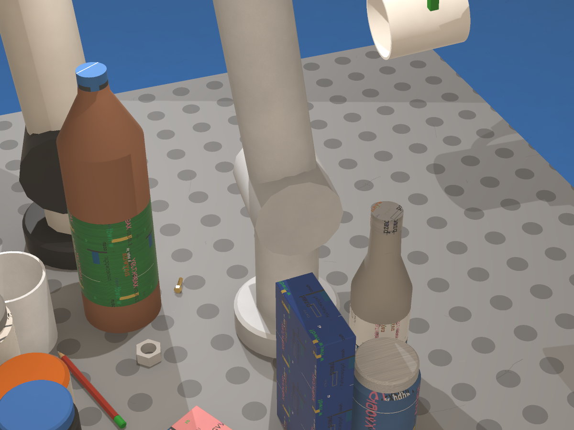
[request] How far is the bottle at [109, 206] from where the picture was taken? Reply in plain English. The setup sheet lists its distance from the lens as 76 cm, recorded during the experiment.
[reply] Based on your figure, 76 cm.
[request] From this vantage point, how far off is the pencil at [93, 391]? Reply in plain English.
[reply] 78.1 cm from the camera.
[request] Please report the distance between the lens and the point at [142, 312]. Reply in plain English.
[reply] The depth is 83.5 cm.
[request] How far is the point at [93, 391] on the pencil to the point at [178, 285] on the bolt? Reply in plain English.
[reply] I get 13.2 cm.
